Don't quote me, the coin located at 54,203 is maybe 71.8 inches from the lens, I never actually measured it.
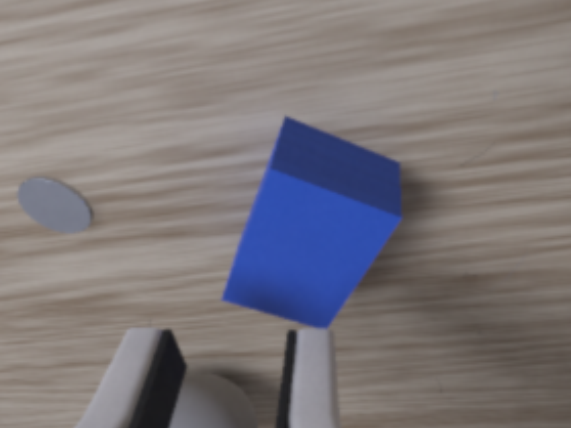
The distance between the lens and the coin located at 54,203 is 7 inches.
